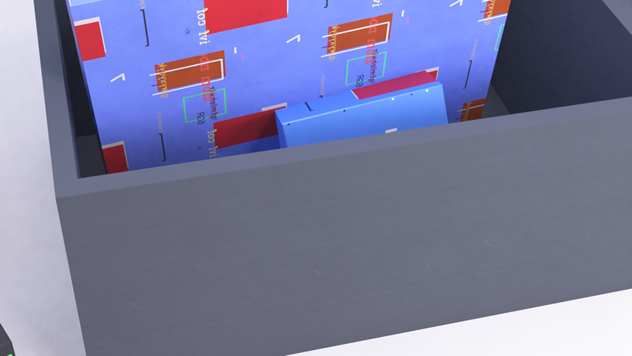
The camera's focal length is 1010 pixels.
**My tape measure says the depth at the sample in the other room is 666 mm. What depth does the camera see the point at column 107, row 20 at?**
543 mm.

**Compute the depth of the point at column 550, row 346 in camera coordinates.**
The point at column 550, row 346 sits about 673 mm away.

